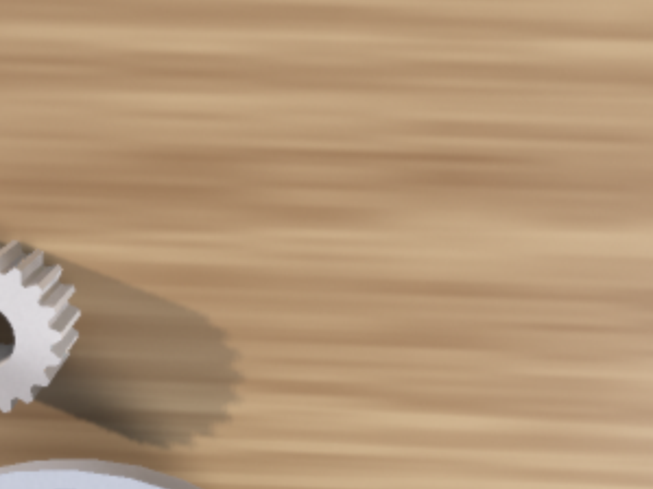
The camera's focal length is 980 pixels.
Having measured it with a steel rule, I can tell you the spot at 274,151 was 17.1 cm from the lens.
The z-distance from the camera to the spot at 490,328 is 17.9 cm.
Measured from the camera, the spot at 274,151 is 17.1 cm away.
